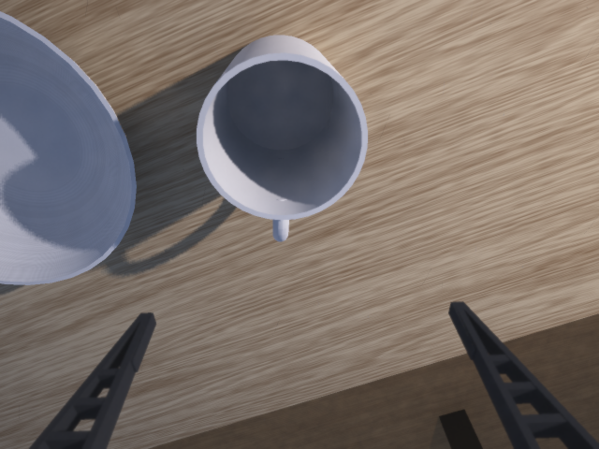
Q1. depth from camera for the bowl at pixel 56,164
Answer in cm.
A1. 30.5 centimeters

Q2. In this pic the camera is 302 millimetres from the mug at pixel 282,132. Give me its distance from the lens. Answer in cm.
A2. 30.2 centimeters

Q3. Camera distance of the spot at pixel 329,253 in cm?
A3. 36.3 centimeters

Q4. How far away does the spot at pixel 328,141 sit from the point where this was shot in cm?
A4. 27.3 centimeters

